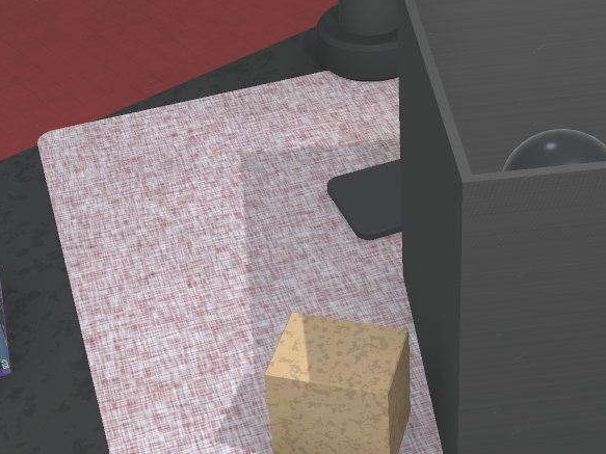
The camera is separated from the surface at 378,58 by 97 centimeters.
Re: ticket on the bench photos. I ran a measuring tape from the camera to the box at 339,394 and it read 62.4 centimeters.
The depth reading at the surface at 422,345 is 71.6 centimeters.
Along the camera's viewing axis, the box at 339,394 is 62.4 centimeters out.
